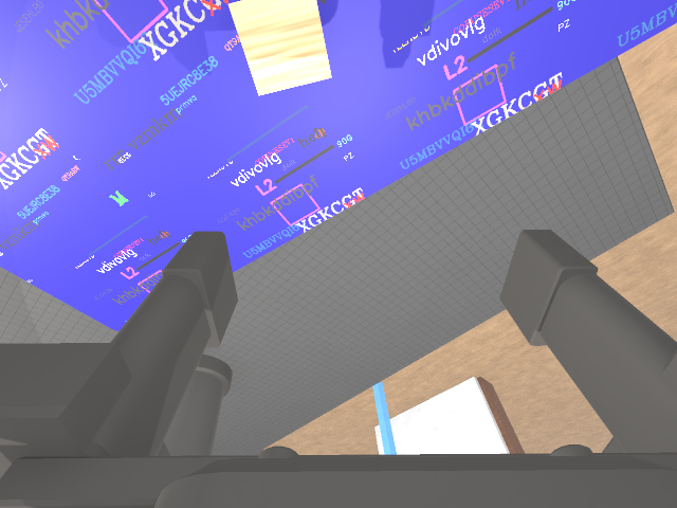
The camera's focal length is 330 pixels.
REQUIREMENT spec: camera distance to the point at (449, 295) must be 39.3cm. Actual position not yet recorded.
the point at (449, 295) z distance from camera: 39.1cm
